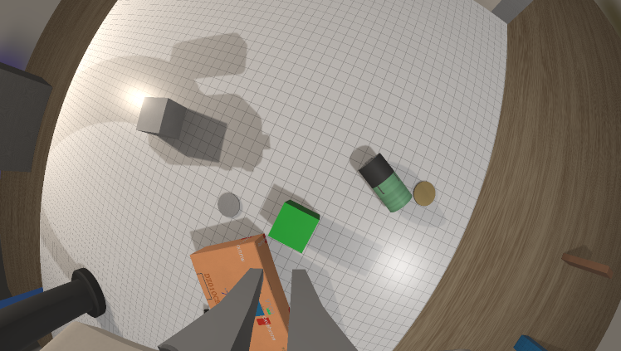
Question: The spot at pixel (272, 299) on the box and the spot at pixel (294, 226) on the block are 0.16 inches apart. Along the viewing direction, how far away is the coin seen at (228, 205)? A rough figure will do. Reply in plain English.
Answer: Somewhere near 9 inches.

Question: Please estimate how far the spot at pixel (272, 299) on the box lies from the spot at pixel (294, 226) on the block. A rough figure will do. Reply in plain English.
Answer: 0.16 inches can't be right. It looks like about 3 inches.

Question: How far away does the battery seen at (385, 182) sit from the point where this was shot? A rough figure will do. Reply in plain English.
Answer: Depth: 8 inches.

